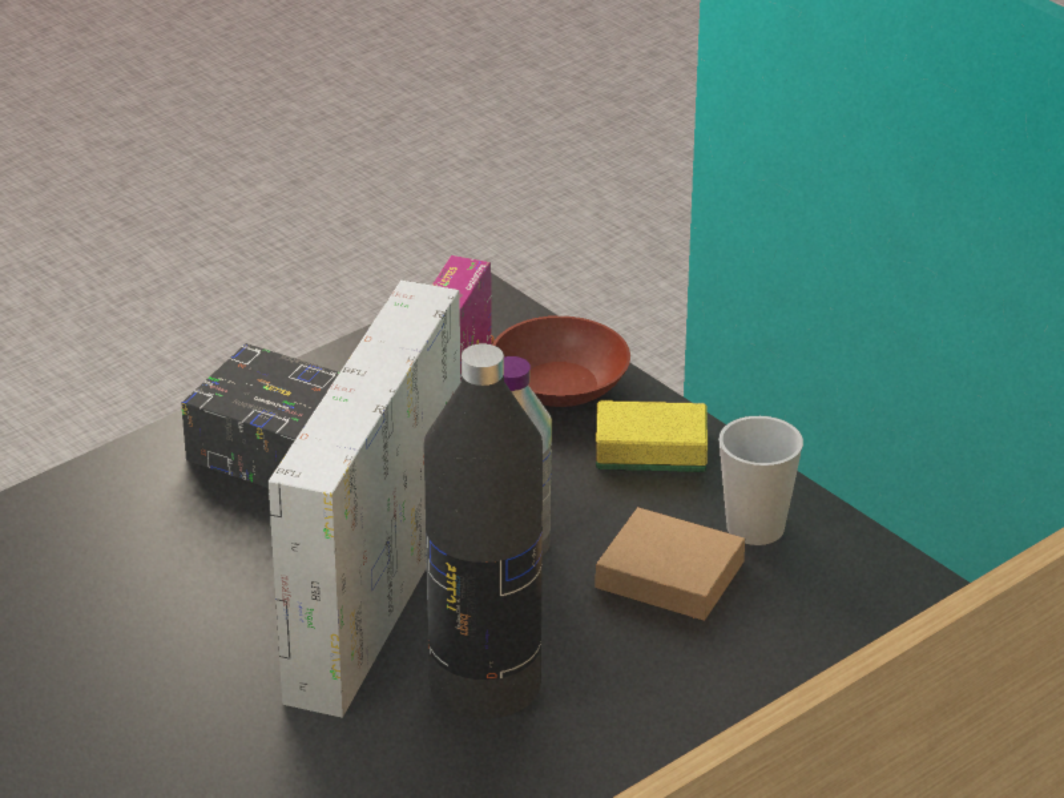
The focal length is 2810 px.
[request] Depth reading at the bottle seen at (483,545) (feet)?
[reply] Approximately 6.8 feet.
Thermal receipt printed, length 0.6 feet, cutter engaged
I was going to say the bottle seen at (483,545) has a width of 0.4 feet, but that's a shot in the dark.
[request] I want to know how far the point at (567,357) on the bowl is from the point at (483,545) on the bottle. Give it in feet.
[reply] Approximately 1.7 feet.
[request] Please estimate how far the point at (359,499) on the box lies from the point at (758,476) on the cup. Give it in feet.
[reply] Approximately 1.2 feet.
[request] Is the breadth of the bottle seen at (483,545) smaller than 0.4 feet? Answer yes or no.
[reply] Yes.
